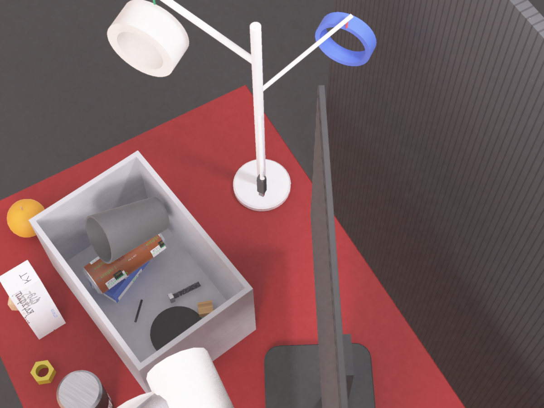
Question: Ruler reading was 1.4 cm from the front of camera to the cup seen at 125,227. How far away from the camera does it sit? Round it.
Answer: 1.4 cm can't be right. It looks like about 1.4 m.

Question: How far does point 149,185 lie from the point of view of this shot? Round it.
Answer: 1.5 m

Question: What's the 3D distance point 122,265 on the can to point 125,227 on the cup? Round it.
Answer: 0.1 m

